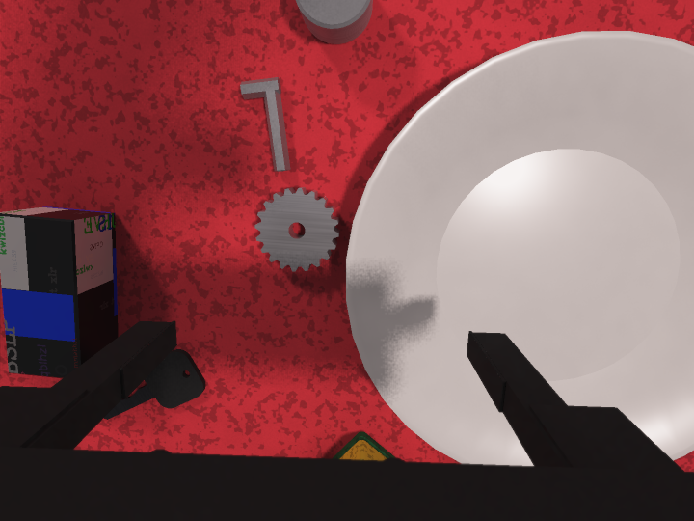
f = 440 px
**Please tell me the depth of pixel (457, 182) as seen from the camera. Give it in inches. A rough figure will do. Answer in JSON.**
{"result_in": 7}

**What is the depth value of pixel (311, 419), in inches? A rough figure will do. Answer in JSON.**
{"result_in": 9}

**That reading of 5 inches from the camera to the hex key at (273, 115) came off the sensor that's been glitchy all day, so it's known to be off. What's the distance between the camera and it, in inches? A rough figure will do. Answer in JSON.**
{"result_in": 7}

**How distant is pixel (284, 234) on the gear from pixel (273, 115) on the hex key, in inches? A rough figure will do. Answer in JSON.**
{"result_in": 2}

